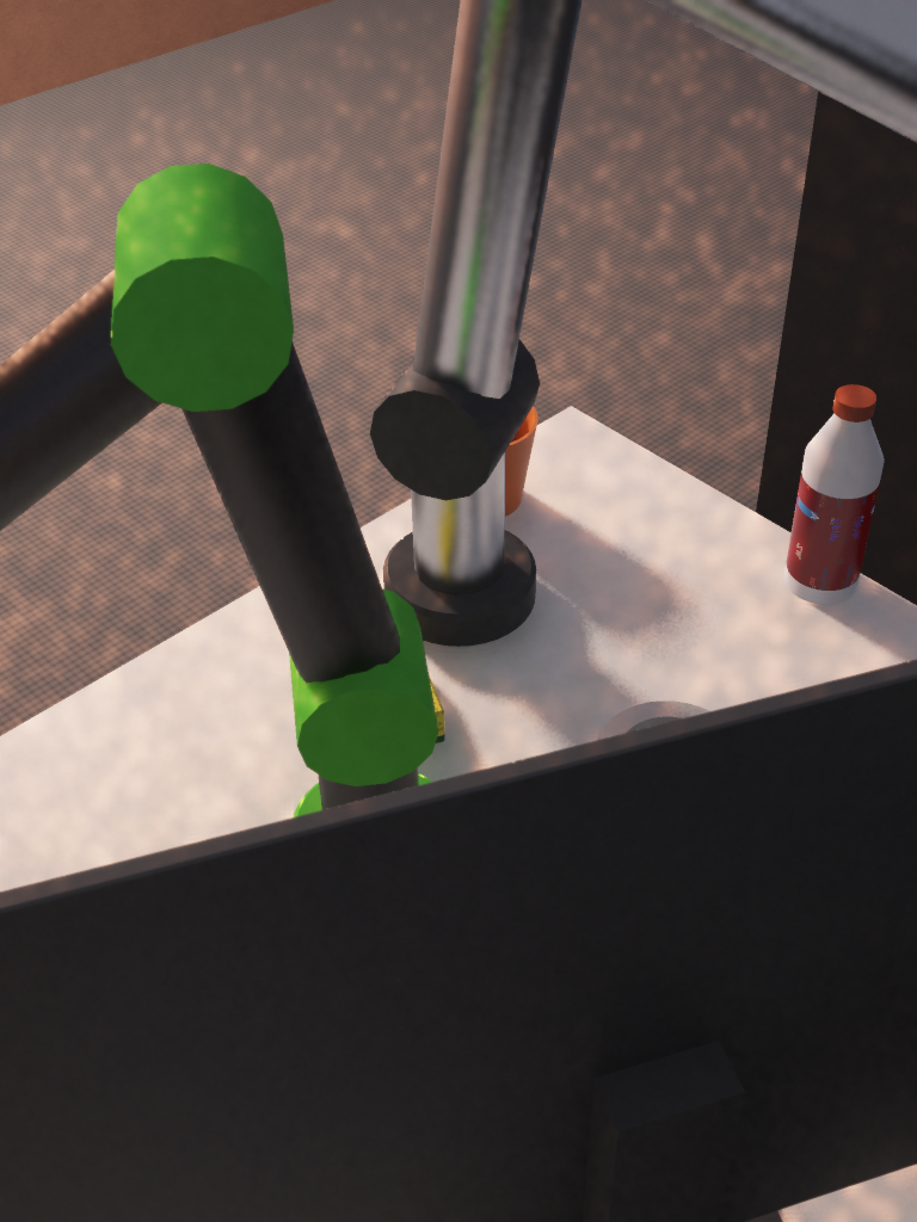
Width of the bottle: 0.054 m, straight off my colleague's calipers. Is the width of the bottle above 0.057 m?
No
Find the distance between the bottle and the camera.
The depth is 1.089 m.
